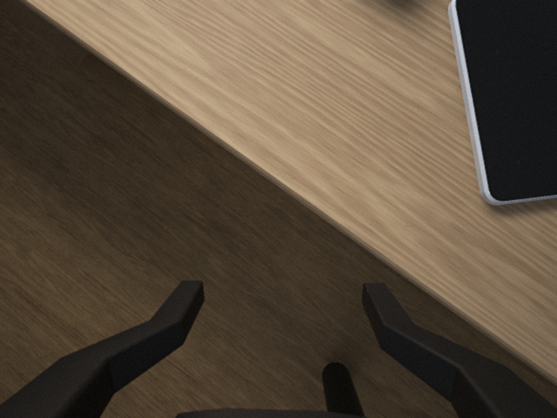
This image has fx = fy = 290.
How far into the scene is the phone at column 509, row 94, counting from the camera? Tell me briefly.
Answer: About 205 mm.
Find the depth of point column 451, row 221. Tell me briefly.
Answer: 210 mm or so.
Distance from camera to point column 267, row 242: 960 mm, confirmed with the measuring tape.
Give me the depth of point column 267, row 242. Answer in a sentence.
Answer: The camera is 960 mm from point column 267, row 242.
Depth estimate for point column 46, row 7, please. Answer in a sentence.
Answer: The depth is 245 mm.
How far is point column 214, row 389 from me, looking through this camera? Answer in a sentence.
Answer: The depth is 939 mm.
